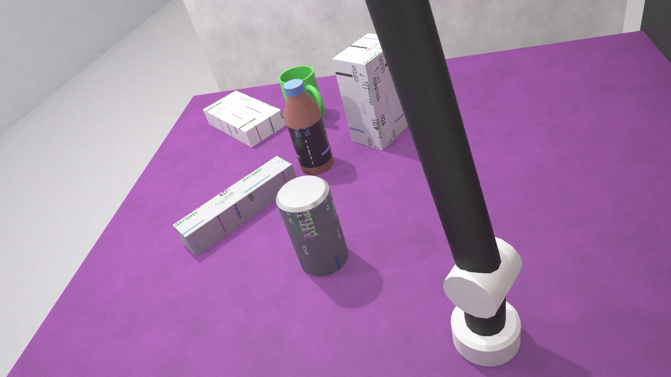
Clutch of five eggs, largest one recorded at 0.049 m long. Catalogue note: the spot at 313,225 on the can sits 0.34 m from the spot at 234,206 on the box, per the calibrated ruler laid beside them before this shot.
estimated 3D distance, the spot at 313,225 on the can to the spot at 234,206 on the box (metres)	0.34
